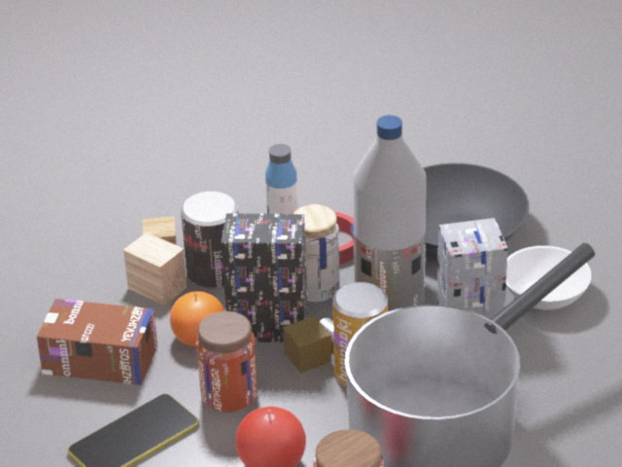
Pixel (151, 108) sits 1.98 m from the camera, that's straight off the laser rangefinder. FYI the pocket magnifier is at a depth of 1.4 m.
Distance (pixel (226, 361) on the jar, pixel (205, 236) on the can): 0.18 m
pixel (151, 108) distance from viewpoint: 1.98 m
